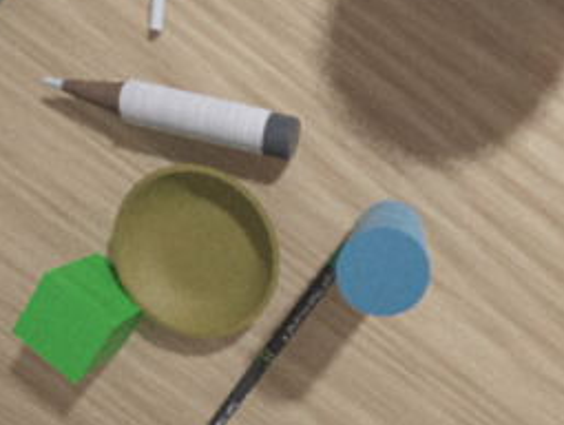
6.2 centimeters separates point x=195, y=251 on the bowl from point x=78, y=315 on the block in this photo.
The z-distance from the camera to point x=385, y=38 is 21.2 centimeters.
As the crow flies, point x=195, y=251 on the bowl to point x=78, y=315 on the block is 6.2 centimeters.
